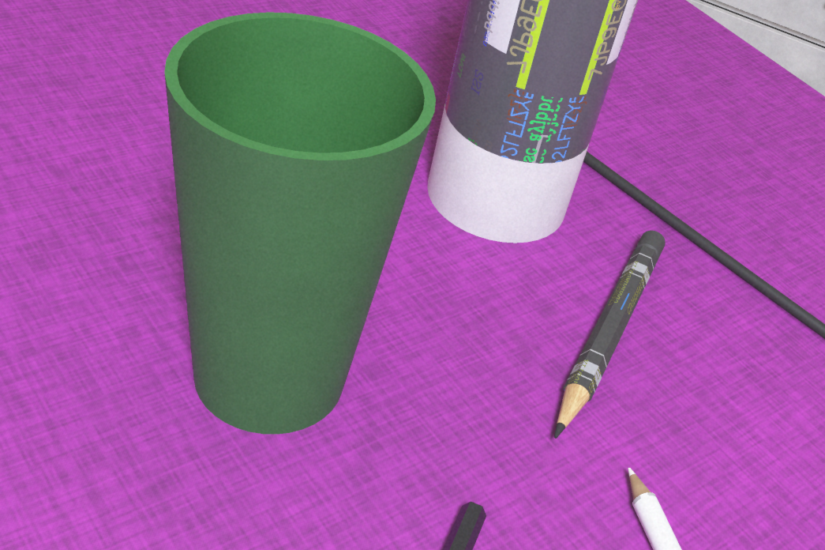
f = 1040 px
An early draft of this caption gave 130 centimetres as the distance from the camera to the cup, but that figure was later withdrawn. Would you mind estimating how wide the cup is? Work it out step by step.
Distance: about 28.0 cm
Opposite edges: (180, 231), (401, 210)
Apparent size = sqrt((401 - 180)^2 + (231 - 210)^2) = 222 px
True size = distance * apparent size / focal length = 28.0 * 222 / 1040 = 6.0 cm
